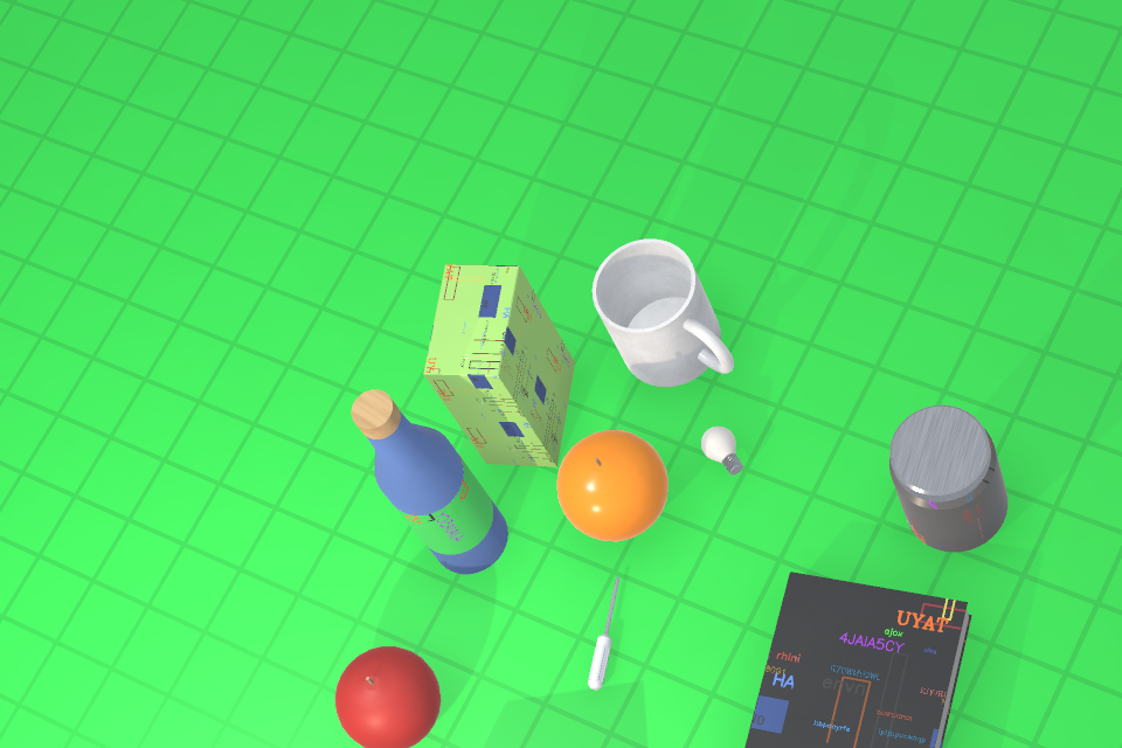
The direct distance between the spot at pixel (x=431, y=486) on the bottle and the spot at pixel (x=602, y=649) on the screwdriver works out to 0.18 m.
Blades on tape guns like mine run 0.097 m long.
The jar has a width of 0.07 m.
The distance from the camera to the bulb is 1.83 m.
